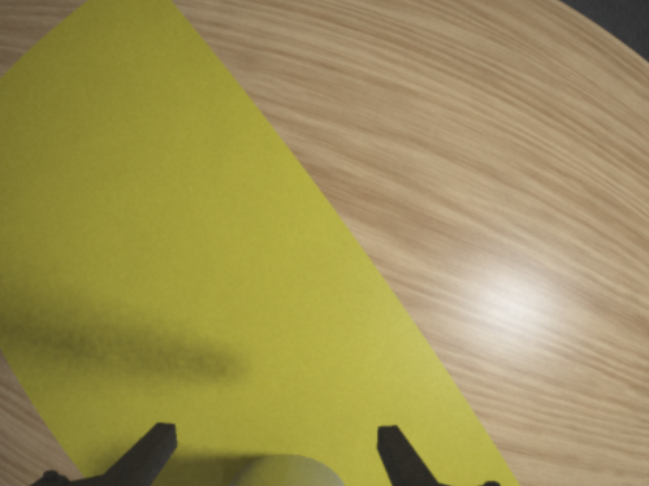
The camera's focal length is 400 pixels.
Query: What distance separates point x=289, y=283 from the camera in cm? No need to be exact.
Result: 22cm from the camera.
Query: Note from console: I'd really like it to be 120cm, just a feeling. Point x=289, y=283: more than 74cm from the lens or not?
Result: No
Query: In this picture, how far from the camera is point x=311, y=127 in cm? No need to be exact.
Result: Point x=311, y=127 sits about 23cm away.
